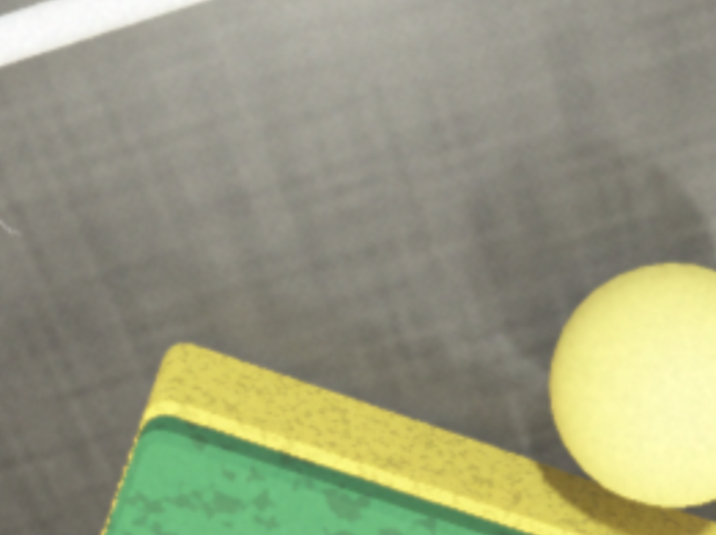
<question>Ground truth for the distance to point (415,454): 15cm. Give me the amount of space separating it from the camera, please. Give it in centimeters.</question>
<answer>15cm from the camera.</answer>
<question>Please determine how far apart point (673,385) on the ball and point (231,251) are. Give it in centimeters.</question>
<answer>It comes to 5cm.</answer>
